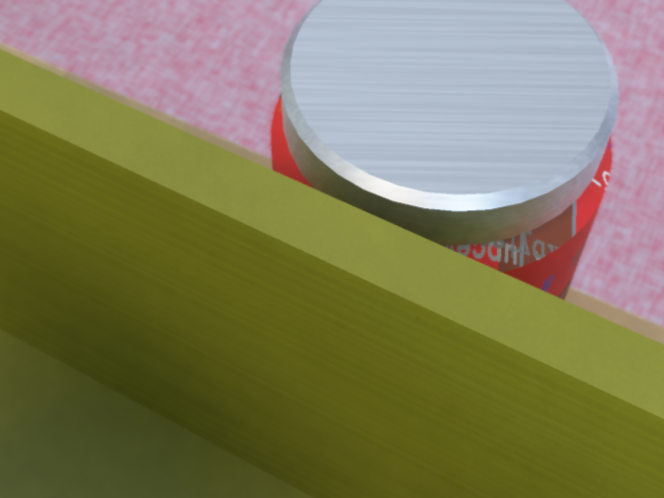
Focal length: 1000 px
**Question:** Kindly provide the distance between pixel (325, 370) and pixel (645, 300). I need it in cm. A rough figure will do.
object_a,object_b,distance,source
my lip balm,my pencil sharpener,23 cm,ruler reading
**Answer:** The straight-line distance between pixel (325, 370) and pixel (645, 300) is 116 cm.

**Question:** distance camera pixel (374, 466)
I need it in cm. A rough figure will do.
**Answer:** Along the camera's viewing axis, pixel (374, 466) is 22 cm out.

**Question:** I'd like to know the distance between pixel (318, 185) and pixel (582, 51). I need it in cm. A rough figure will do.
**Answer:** Pixel (318, 185) and pixel (582, 51) are 6 cm apart.

